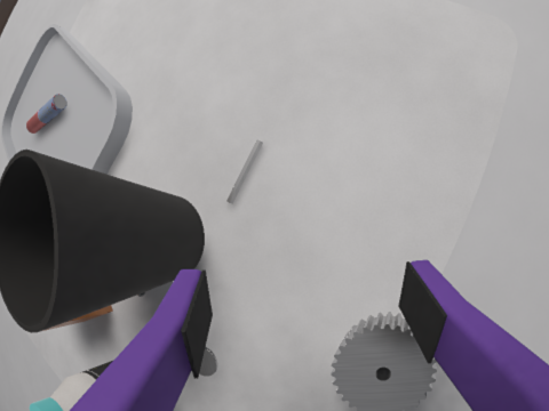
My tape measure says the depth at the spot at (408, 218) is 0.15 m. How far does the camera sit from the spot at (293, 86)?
0.177 m

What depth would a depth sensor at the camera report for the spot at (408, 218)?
0.15 m

